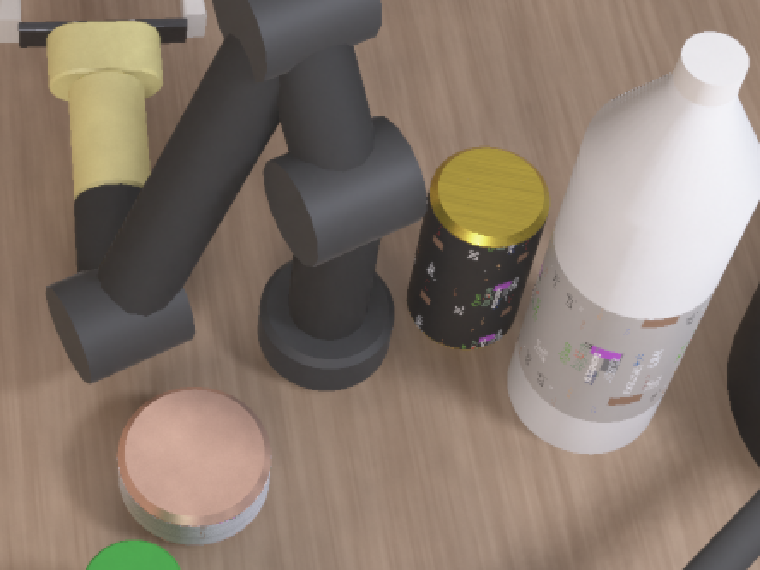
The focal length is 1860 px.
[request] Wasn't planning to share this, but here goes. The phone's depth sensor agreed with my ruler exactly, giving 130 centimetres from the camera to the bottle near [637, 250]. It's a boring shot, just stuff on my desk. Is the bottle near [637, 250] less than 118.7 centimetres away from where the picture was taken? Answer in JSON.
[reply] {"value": false}
